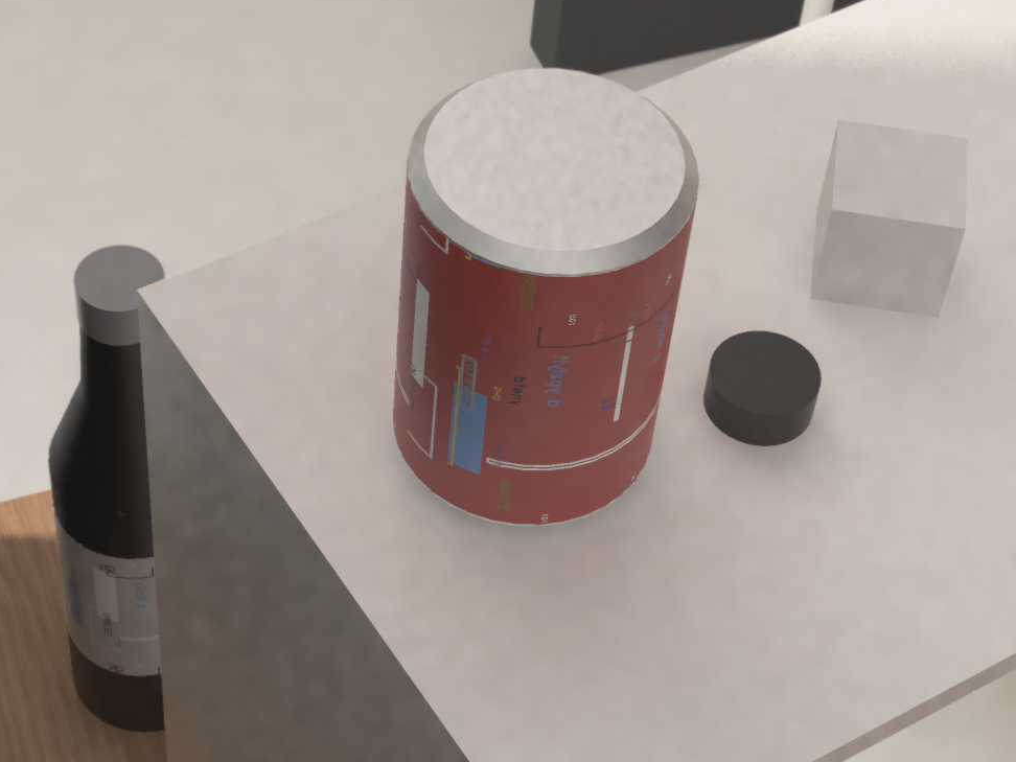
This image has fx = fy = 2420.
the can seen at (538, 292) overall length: 0.13 m
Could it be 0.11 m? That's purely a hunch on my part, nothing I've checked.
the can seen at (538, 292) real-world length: 0.13 m
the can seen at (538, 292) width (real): 0.07 m
